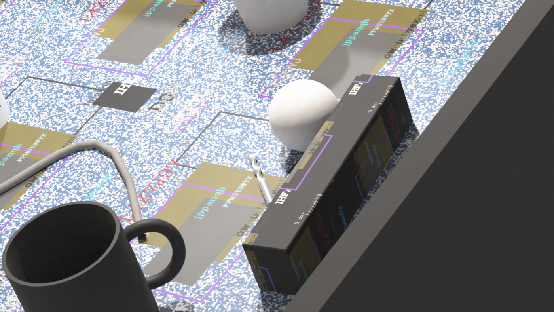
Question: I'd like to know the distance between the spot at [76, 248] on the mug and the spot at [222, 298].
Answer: approx. 11.7cm

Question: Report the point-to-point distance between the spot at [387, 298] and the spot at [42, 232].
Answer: approx. 39.8cm

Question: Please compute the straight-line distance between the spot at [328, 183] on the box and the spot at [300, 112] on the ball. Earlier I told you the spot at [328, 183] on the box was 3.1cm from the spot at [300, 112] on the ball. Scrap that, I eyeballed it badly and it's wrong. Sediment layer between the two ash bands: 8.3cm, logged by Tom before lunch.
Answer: approx. 9.6cm

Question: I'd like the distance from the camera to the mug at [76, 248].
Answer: approx. 134.5cm

